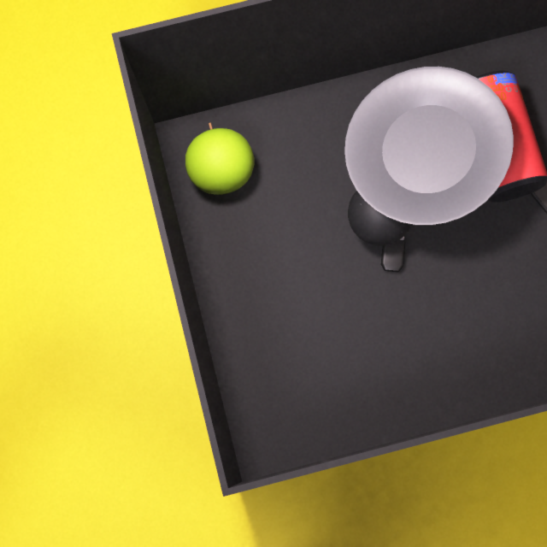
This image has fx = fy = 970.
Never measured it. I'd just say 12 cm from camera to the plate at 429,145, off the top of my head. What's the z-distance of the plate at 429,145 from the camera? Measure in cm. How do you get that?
Physical size ≈ 16.2 cm
Edge pixels: (345, 145), (512, 145)
Size in pixels = 512 − 345 = 167 px
Depth = focal length × physical size / size in pixels = 970 × 16.2 / 167 = 94.1 cm
